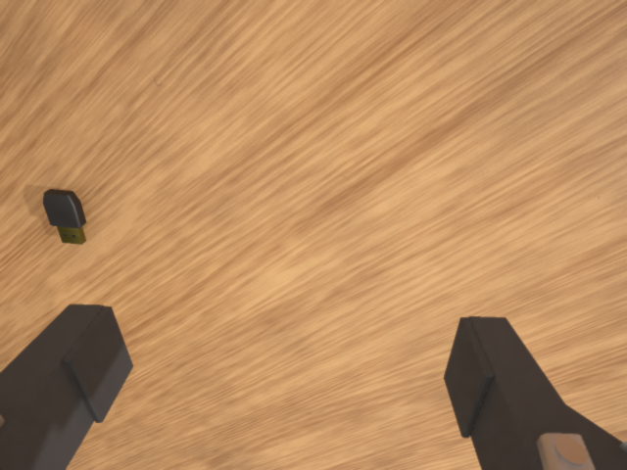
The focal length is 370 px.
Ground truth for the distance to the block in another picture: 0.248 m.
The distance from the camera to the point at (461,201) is 0.192 m.
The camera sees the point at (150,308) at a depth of 0.246 m.
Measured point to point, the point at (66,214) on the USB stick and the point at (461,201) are 0.212 m apart.
